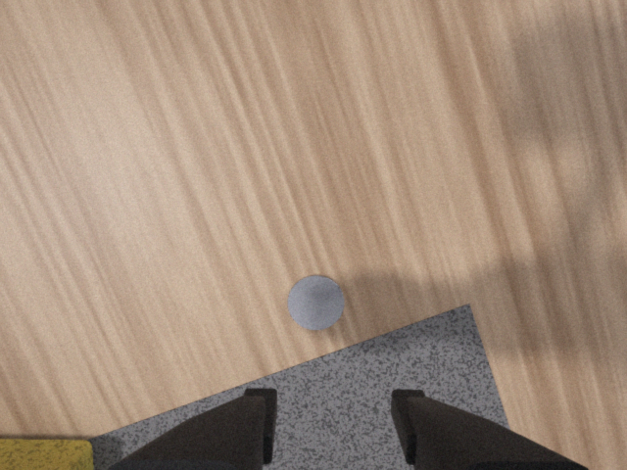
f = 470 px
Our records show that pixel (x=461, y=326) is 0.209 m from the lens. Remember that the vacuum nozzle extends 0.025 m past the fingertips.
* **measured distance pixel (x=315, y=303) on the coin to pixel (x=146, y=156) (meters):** 0.095
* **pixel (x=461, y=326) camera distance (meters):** 0.209
